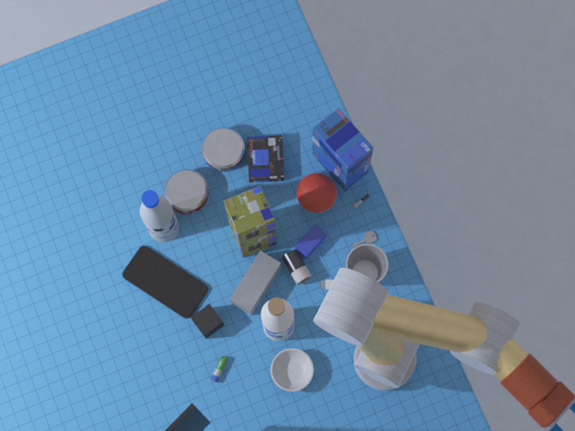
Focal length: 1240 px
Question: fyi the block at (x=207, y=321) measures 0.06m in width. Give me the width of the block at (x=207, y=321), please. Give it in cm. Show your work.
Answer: Real size = 6.0 cm (given)
So the width is 6.0 cm.
